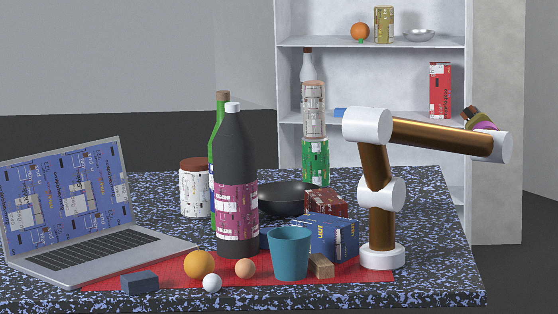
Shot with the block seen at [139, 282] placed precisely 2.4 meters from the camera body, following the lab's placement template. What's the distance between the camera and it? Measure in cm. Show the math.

Depth = 240.0 cm (given)
Answer: 240.0 cm
